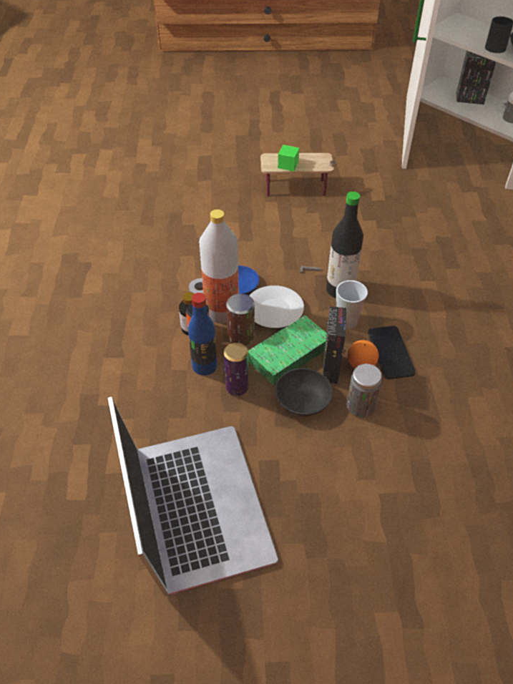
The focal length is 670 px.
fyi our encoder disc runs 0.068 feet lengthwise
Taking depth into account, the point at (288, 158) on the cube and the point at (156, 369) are 2.5 feet apart.
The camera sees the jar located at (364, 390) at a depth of 4.7 feet.
